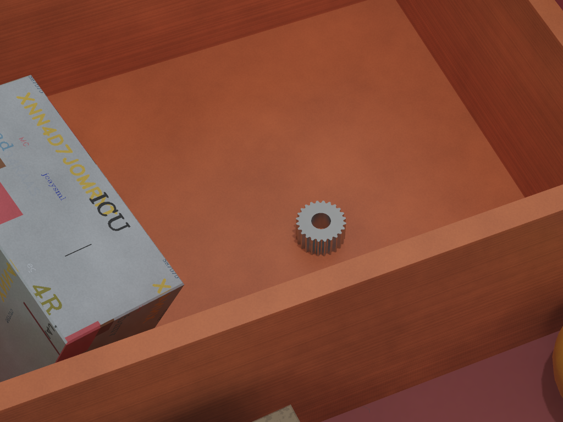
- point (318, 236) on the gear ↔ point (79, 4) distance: 0.182 meters
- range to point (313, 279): 0.484 meters
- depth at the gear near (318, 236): 0.62 meters
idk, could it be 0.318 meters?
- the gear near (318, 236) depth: 0.62 meters
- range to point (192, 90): 0.697 meters
